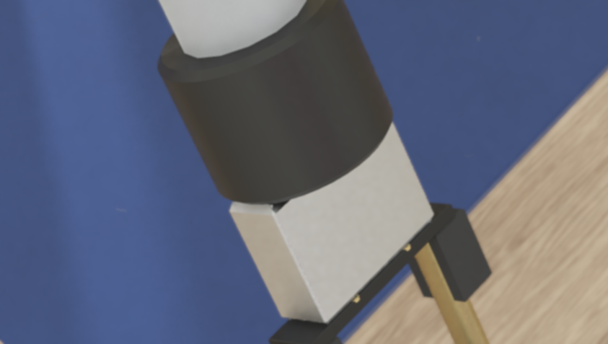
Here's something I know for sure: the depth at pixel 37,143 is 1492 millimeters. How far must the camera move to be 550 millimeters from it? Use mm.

942 millimeters

